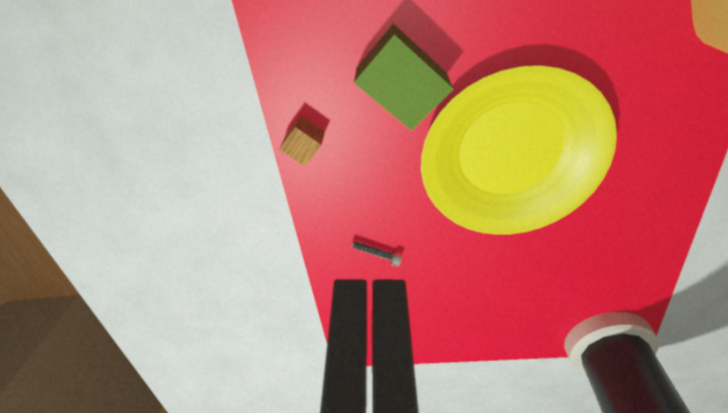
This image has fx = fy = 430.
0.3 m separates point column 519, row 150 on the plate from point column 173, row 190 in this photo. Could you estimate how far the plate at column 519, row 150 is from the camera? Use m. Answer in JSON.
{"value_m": 0.347}
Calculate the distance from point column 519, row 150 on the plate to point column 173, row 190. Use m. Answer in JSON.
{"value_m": 0.3}
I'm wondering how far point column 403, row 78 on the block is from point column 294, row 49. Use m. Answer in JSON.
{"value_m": 0.085}
